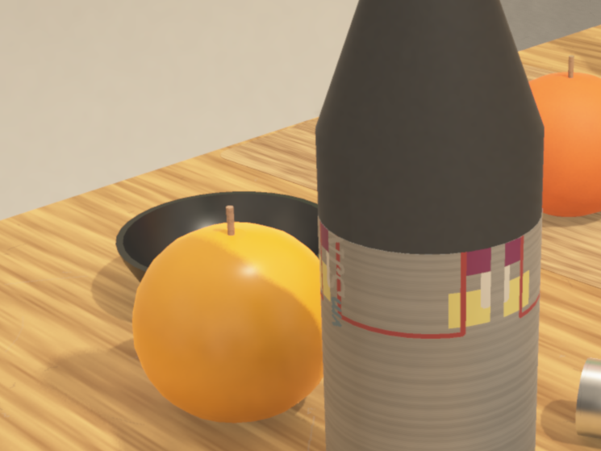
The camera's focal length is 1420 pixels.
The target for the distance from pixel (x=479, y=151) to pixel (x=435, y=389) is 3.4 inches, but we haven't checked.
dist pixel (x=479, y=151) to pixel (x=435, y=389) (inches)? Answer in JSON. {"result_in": 2.6}
